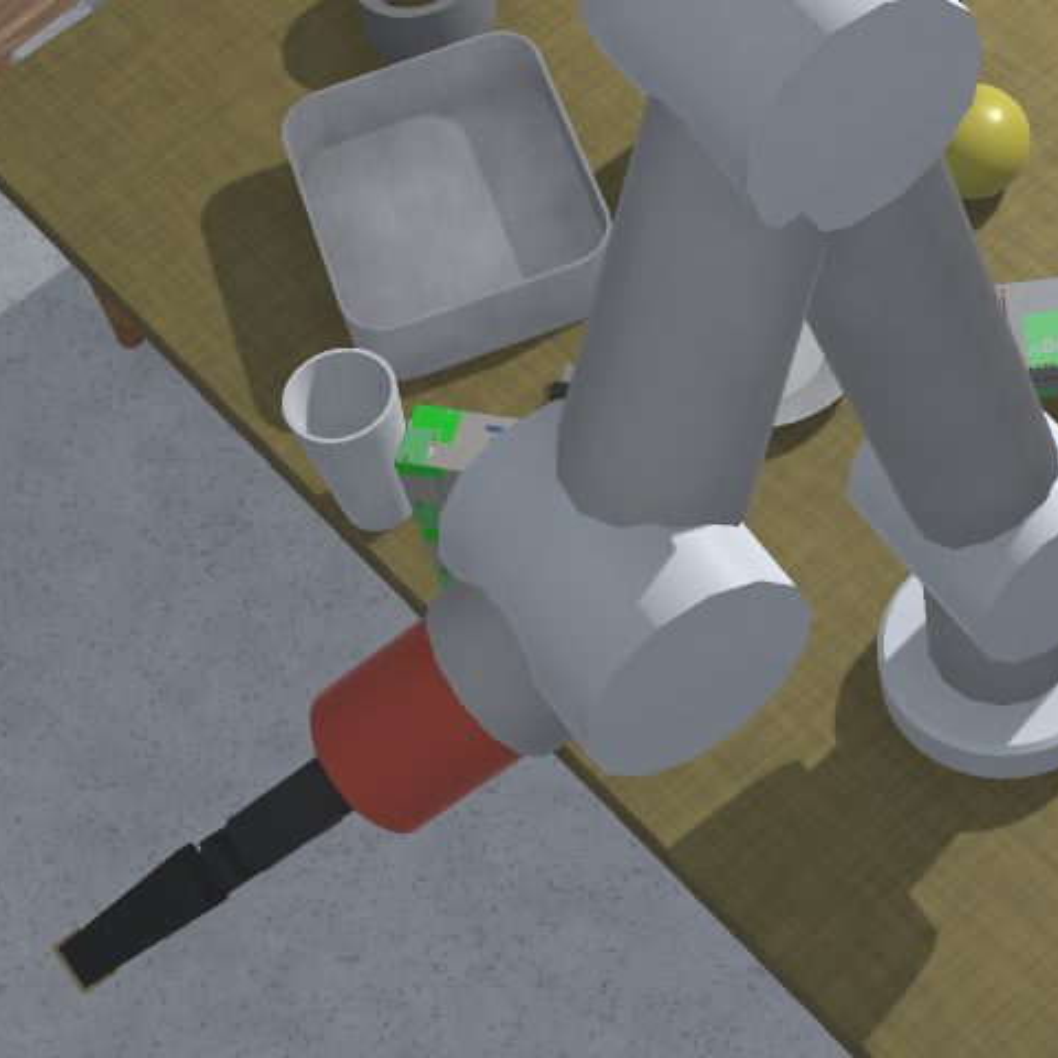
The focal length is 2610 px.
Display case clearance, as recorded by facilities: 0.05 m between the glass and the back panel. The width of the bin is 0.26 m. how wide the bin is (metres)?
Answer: 0.26 m
